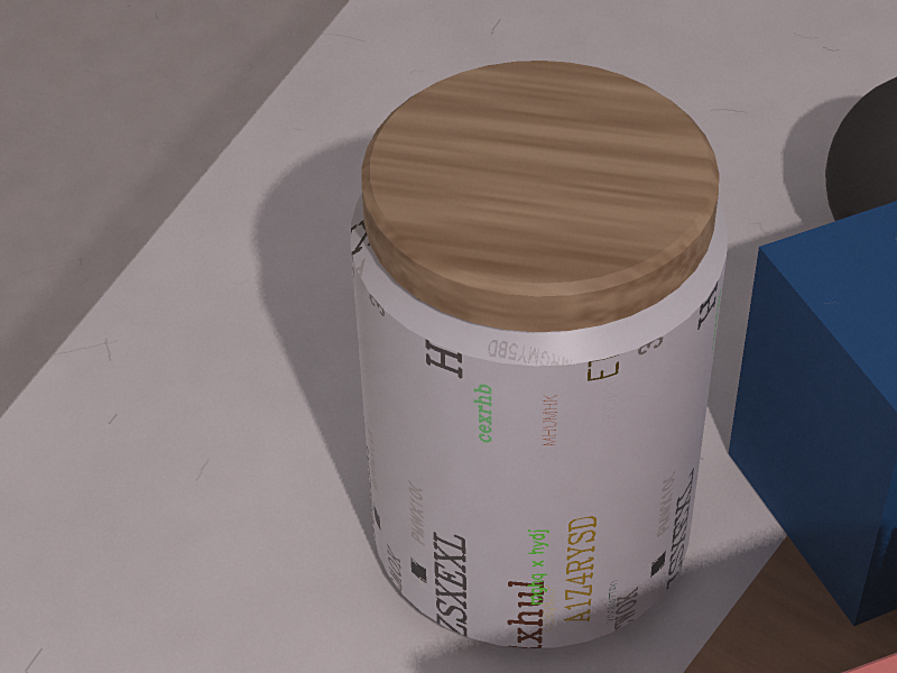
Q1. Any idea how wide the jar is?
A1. Approximately 8.5 centimeters.

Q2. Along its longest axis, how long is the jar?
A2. Approximately 15.4 centimeters.

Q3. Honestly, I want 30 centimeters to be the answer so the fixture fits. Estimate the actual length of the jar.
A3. Approximately 15.4 centimeters.

